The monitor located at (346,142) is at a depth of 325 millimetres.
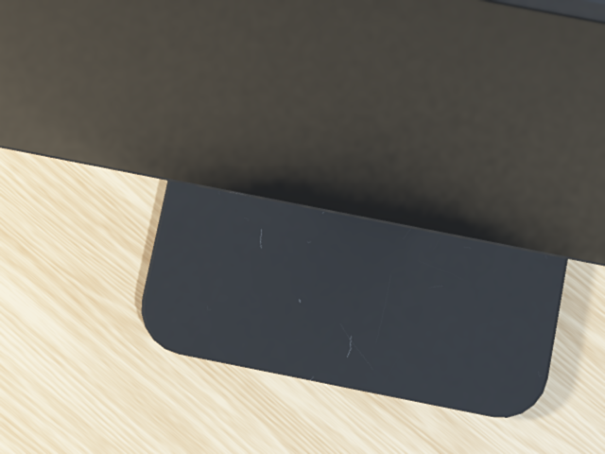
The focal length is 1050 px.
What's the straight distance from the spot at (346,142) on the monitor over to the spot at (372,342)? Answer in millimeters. 235 millimetres
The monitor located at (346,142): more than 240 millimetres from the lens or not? yep
